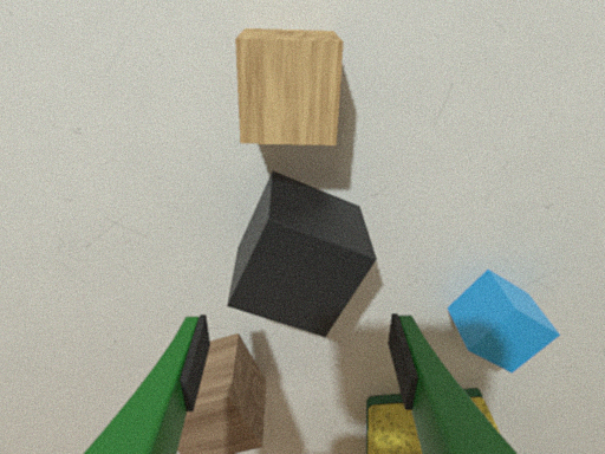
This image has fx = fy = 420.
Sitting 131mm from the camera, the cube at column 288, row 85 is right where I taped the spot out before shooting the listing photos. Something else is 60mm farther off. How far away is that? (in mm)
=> 191
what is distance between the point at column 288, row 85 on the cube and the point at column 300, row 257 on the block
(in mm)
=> 59
